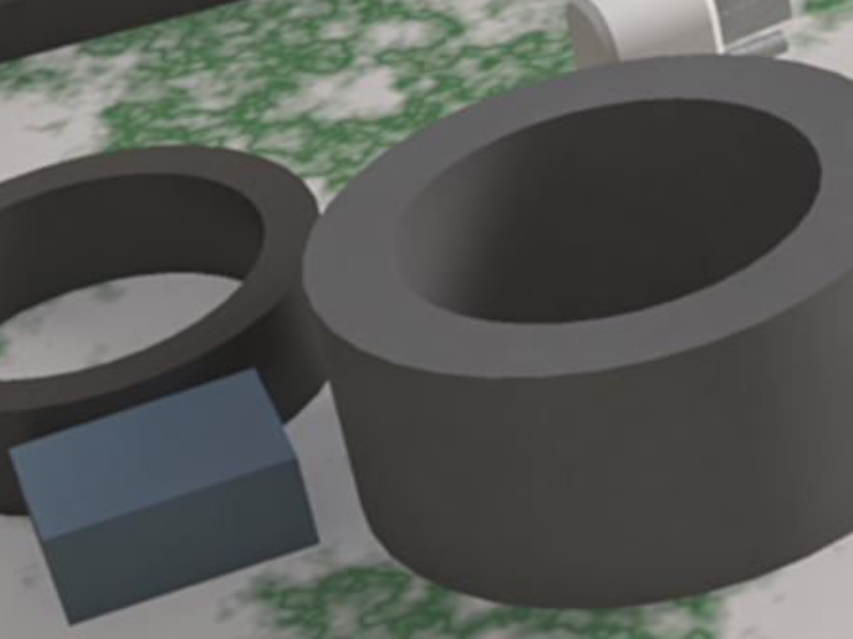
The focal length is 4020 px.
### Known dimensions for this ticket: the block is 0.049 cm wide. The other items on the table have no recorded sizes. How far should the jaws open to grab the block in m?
I think there's been a mix-up: it looks like 0.049 meters, not 0.049 cm.

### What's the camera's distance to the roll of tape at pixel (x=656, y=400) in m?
0.668 meters.

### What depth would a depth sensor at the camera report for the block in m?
0.726 meters.

